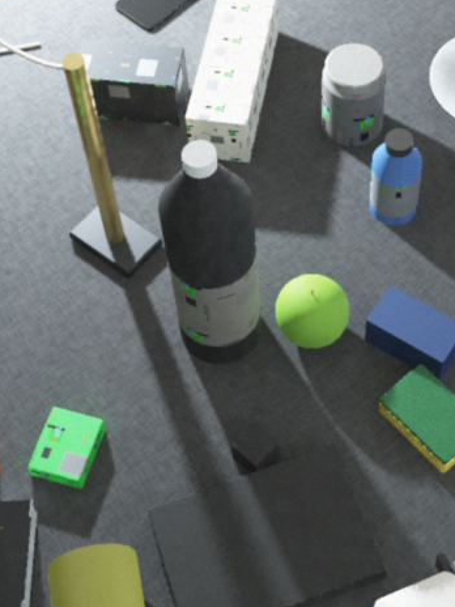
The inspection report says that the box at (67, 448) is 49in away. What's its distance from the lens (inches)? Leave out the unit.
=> 49
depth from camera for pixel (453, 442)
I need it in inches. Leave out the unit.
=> 47.8
